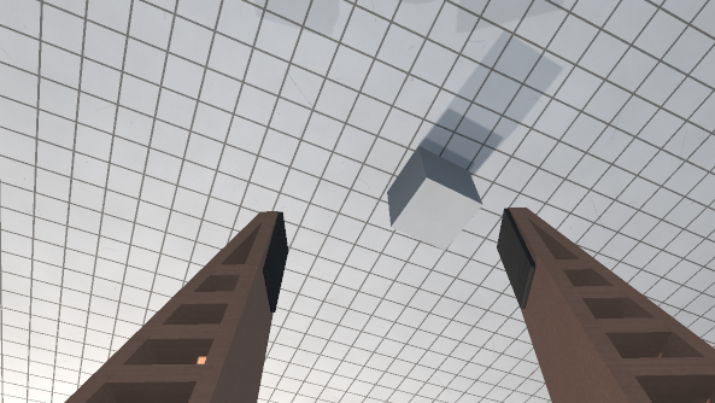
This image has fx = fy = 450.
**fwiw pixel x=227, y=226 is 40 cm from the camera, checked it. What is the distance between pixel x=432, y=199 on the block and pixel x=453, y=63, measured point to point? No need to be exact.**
Measured in 3D, the distance from pixel x=432, y=199 on the block to pixel x=453, y=63 is 10 cm.

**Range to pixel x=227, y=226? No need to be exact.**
Measured from the camera, pixel x=227, y=226 is 40 cm away.

